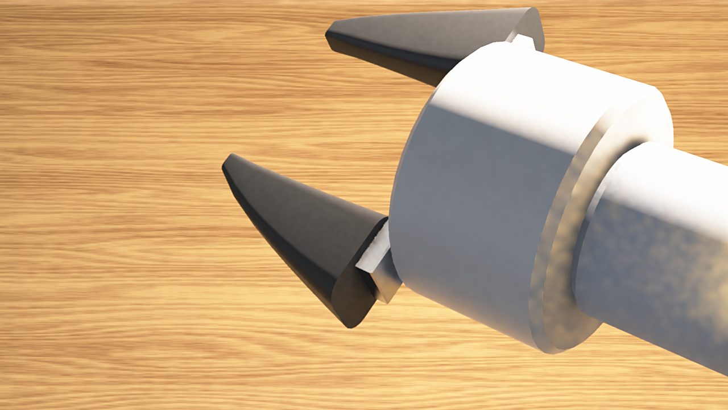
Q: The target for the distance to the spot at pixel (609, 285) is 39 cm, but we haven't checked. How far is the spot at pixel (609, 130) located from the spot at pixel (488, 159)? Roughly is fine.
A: 3 cm.
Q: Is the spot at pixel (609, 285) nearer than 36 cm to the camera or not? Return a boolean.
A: True
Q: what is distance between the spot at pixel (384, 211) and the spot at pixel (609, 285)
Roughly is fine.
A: 52 cm.
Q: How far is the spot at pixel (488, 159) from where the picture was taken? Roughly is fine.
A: 28 cm.
